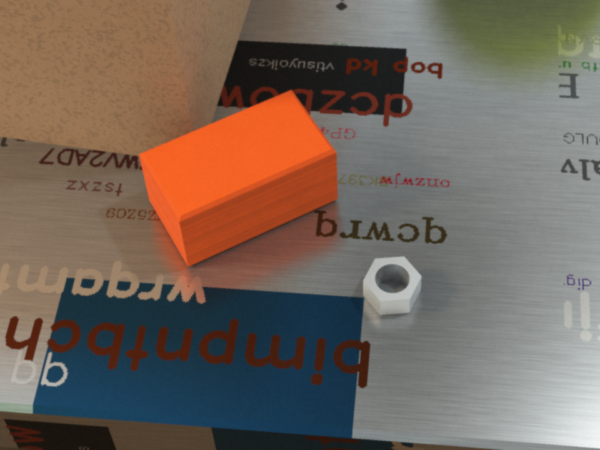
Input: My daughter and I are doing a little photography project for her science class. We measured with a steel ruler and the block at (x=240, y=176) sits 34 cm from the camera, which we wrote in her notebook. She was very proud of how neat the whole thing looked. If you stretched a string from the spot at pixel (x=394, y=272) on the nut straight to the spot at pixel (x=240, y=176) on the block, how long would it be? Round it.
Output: 5 cm
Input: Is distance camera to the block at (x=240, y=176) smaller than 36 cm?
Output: Yes
